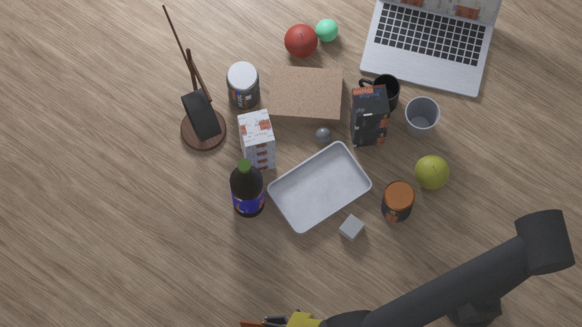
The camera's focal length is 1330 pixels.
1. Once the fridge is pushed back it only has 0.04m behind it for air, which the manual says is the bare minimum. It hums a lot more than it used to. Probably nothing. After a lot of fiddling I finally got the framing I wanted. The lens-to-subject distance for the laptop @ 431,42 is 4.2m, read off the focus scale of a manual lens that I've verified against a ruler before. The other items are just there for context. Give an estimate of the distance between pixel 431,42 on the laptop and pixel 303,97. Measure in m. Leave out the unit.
0.46
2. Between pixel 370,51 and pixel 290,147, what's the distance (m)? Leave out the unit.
0.4
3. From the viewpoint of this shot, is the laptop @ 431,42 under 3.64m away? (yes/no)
no
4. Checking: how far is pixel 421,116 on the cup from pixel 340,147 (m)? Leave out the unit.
0.27
